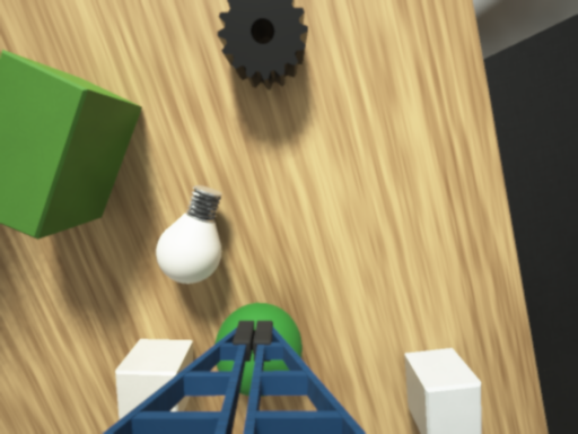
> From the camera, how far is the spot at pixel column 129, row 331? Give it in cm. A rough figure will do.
I'd say 18 centimeters.
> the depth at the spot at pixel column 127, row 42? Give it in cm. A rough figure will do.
The spot at pixel column 127, row 42 sits about 16 centimeters away.
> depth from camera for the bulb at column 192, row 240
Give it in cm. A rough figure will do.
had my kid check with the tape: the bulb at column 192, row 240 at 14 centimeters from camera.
14 centimeters.
